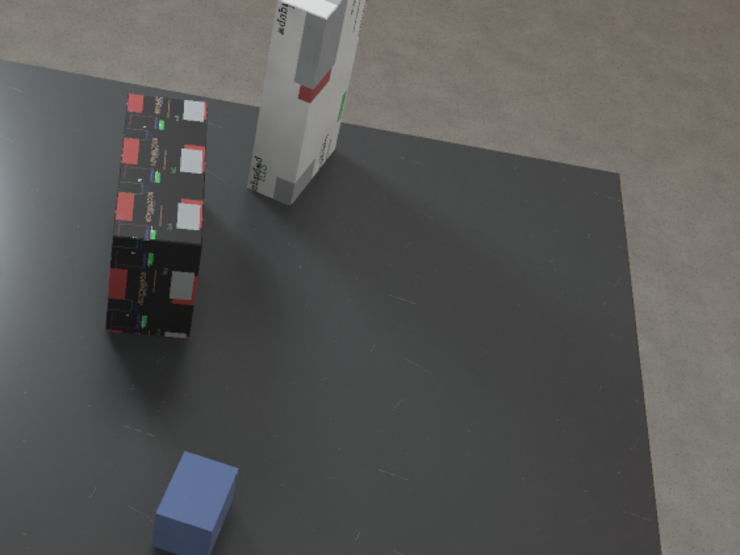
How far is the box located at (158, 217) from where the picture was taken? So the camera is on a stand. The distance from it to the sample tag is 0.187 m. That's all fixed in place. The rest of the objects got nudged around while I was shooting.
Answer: Approximately 0.944 m
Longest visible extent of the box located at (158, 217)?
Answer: Approximately 0.181 m
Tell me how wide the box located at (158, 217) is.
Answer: Approximately 0.059 m
